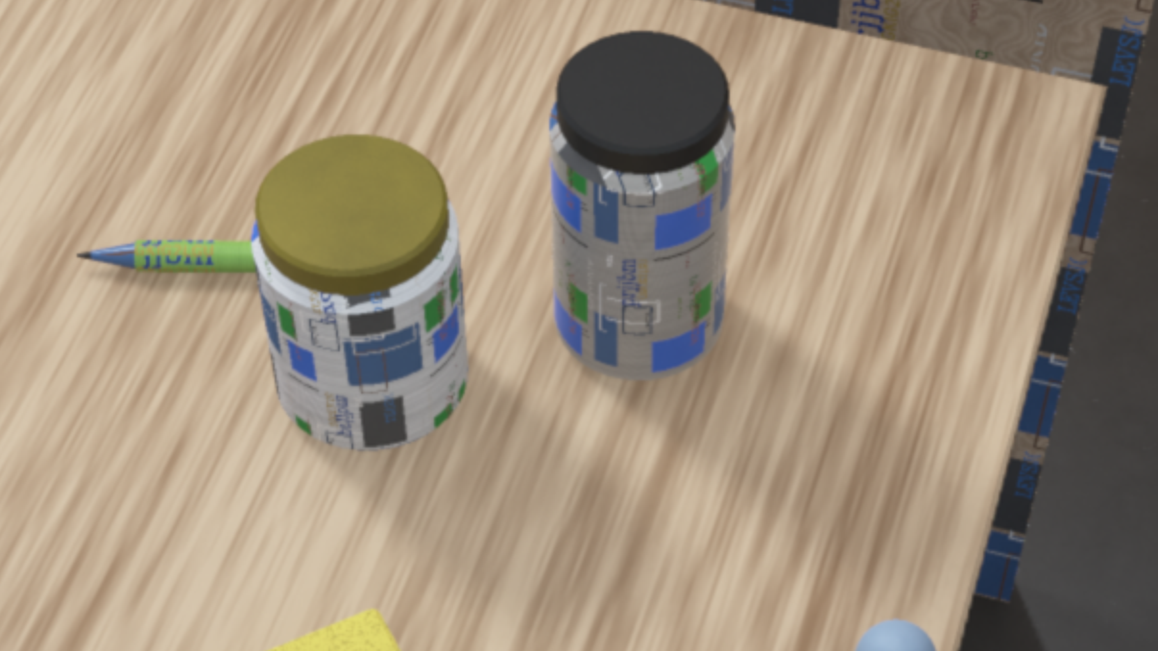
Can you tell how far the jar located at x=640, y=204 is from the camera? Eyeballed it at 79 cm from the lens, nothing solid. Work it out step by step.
Physical size ≈ 7.1 cm
Edges: (552, 205), (728, 205)
Apparent size = 728 - 552 = 176 px
Focal length ≈ 2500 px
Depth = focal length * physical size / apparent size = 2500 * 7.1 / 176 = 100.9 cm
